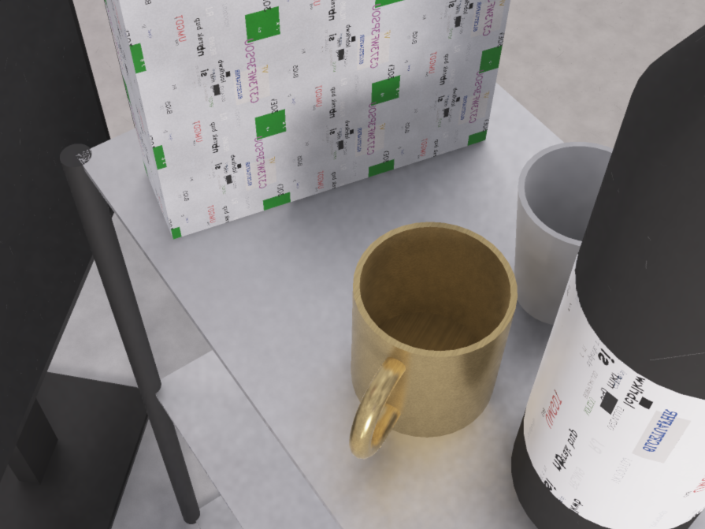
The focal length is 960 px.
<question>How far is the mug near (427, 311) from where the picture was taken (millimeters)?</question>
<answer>509 millimeters.</answer>
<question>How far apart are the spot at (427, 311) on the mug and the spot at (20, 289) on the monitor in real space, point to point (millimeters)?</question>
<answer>529 millimeters.</answer>
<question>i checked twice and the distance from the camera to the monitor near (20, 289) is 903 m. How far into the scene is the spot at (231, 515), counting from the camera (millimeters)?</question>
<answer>1039 millimeters.</answer>
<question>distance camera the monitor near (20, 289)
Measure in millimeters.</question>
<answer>I think there's been a mix-up: it looks like 903 millimeters, not 903 m.</answer>
